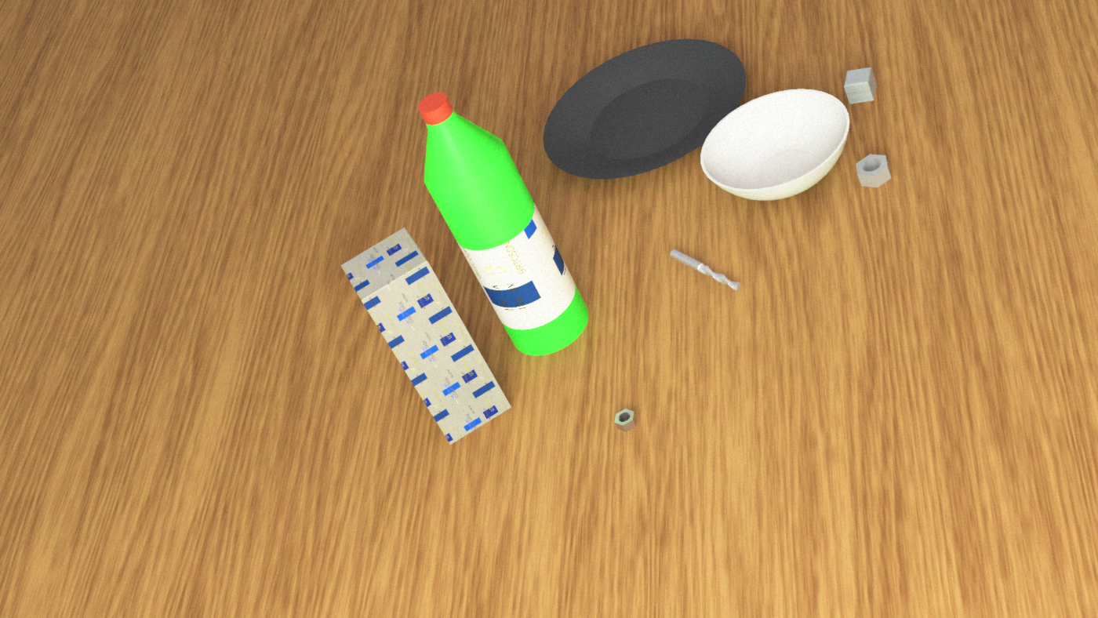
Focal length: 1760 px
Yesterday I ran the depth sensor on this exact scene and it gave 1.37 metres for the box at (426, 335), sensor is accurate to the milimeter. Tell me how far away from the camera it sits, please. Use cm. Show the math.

Depth = 137.0 cm (from the question)
There's nothing to calculate: the depth is 137.0 cm.
